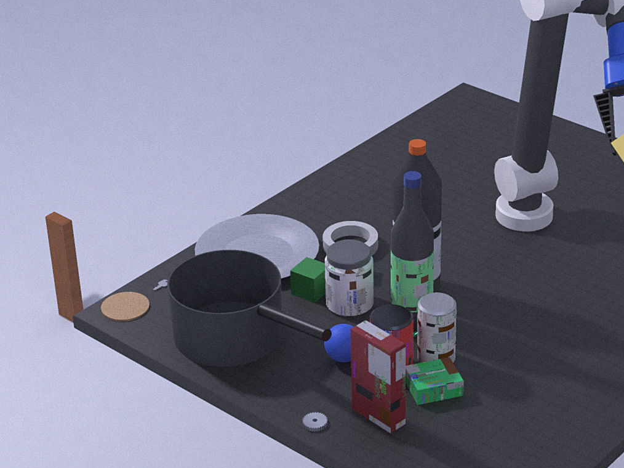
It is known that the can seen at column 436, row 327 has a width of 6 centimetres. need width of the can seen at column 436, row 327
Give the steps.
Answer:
Physical size ≈ 6.0 cm (your figure)
No estimate is needed, so the answer is 6.0 cm.
